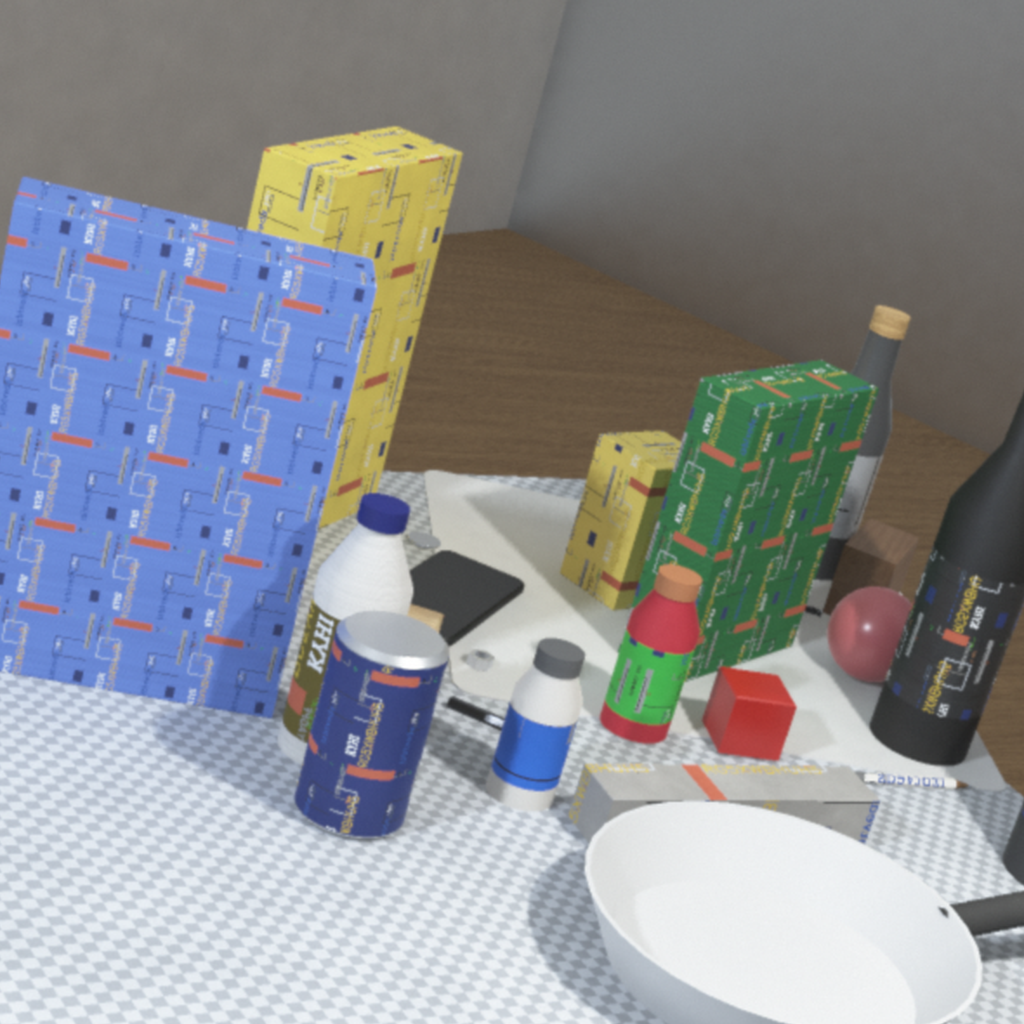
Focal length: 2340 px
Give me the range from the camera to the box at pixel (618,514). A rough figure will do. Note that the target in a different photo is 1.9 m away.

around 1.8 m

